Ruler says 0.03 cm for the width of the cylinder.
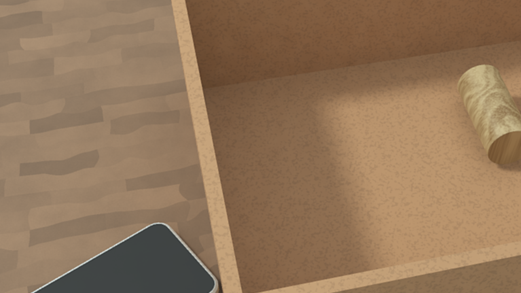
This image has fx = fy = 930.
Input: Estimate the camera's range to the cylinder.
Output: 0.68 m
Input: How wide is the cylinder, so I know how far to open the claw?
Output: That 0.03 cm doesn't fit this picture. I'd estimate 0.03 m.
